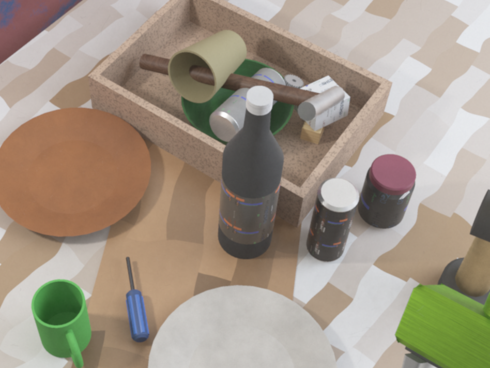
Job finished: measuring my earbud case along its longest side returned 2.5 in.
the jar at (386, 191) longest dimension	4.3 in
